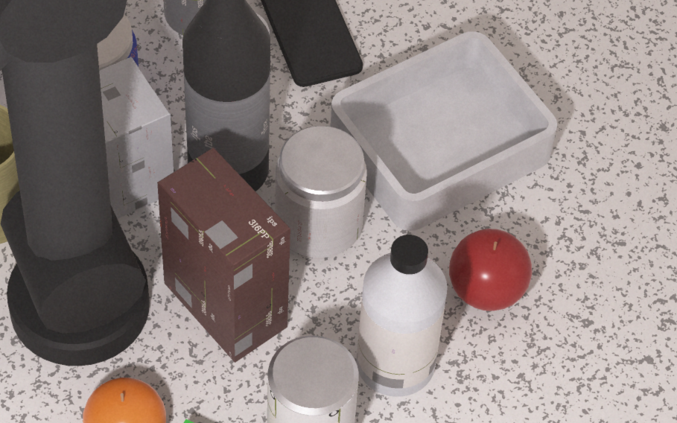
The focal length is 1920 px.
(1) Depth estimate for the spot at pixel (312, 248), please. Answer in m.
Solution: Along the camera's viewing axis, the spot at pixel (312, 248) is 1.74 m out.
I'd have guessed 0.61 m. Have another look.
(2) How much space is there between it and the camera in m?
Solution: The spot at pixel (312, 248) is at a depth of 1.74 m.
